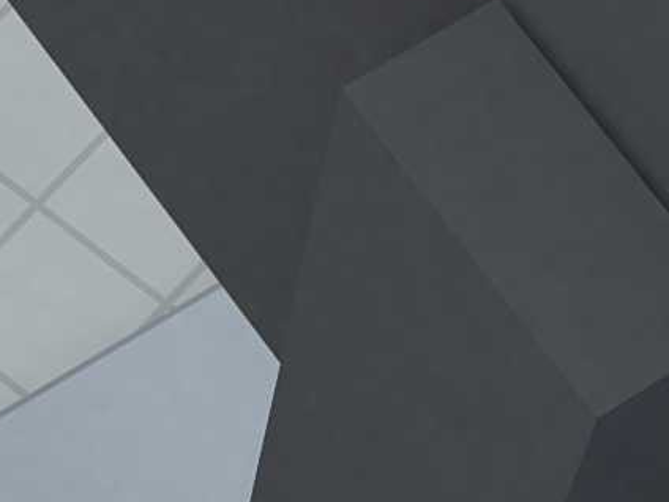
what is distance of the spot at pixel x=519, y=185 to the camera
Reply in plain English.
I'd estimate 22 in.

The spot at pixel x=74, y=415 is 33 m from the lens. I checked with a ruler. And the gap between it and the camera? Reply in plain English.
33 m can't be right. It looks like about 33 in.

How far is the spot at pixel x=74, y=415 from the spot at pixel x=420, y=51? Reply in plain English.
Around 11 in, point to point.

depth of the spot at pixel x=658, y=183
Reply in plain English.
About 22 in from the camera.

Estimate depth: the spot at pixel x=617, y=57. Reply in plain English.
Somewhere near 22 in.

